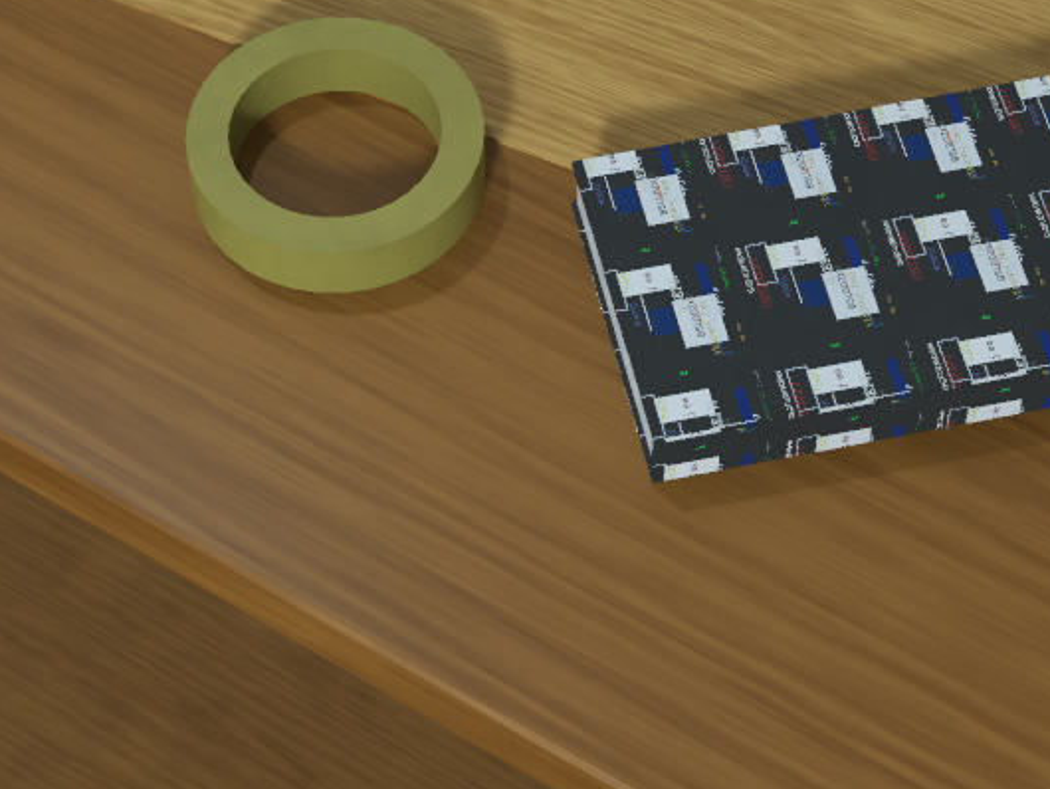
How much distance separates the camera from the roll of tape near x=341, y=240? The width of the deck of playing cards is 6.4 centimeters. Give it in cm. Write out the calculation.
Physical size ~ 10.4 cm
Edge pixels: (189, 155), (484, 155)
Size in pixels = 484 - 189 = 295 px
Focal length ~ 3440 px
Distance from the camera = focal length * physical size / size in pixels = 3440 * 10.4 / 295 = 121.3 cm
